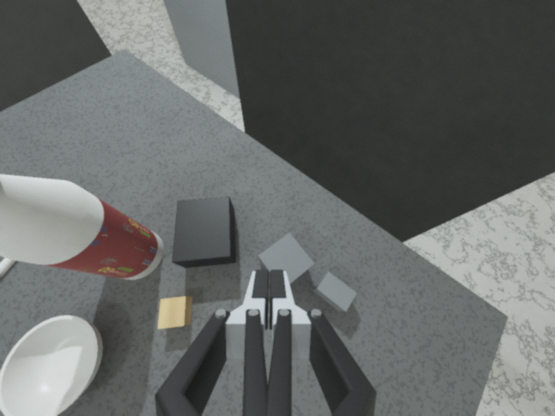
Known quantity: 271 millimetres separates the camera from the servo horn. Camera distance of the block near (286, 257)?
223 millimetres
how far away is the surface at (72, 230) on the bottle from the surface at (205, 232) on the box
107 millimetres
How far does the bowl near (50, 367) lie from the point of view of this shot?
210 millimetres
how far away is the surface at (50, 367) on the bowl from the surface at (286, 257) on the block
255 millimetres
